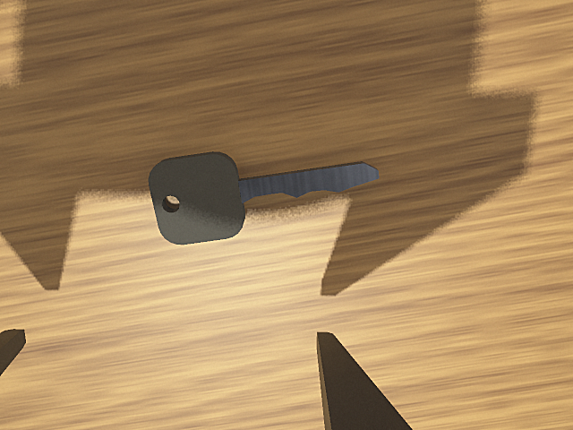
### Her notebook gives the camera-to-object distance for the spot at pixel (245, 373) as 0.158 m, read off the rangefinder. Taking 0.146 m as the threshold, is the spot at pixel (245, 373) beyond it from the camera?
Yep.

